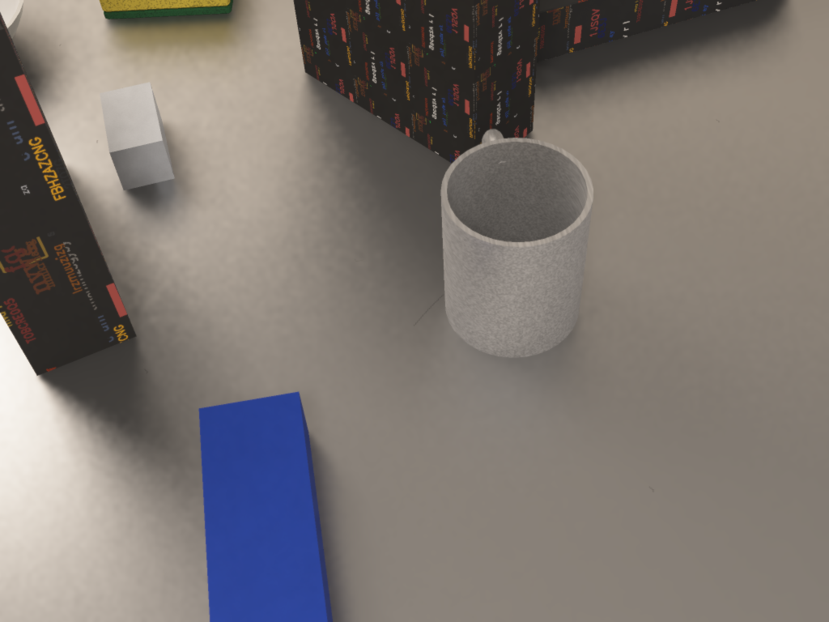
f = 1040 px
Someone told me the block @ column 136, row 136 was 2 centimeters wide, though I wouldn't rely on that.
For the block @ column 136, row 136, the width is 3.5 centimeters.
